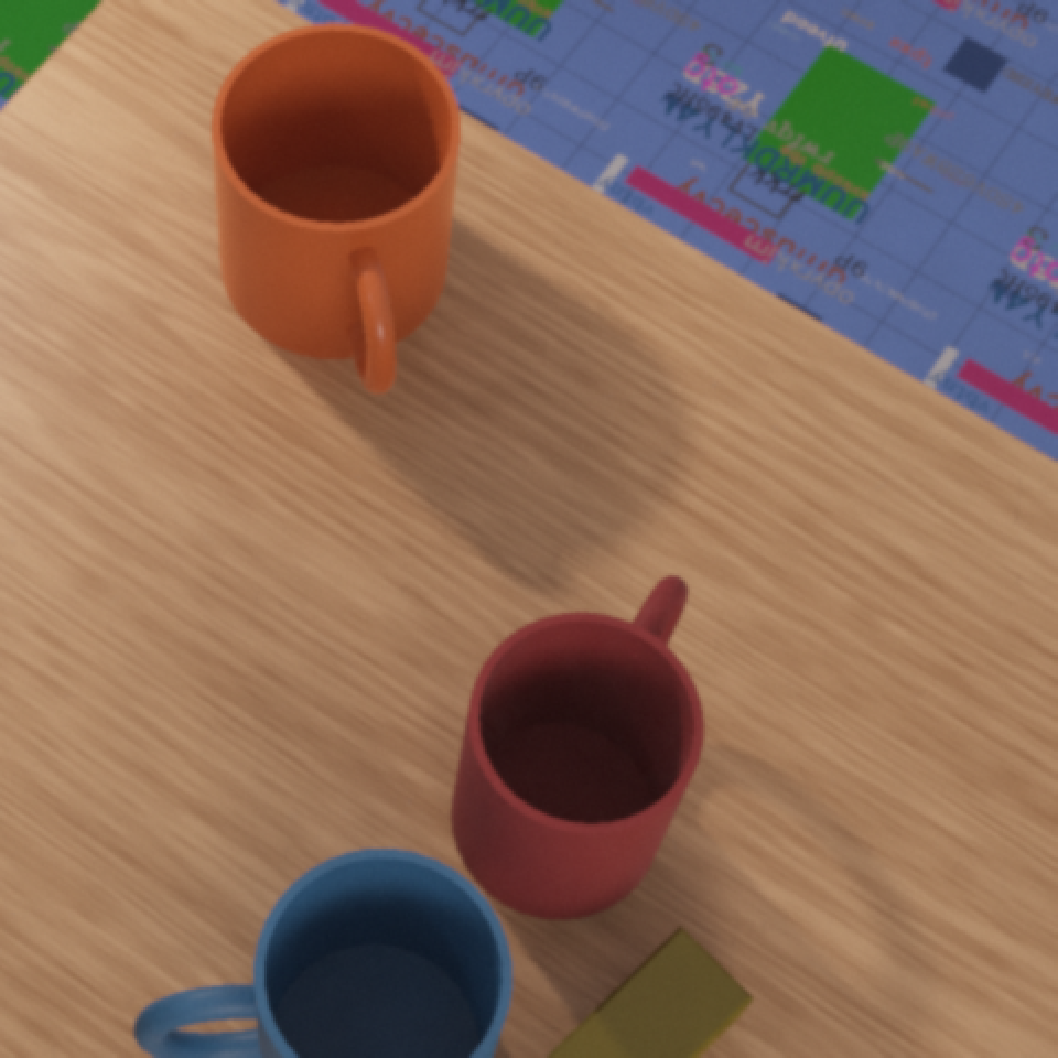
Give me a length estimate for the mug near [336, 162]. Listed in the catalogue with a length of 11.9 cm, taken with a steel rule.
It's 11.9 cm long.

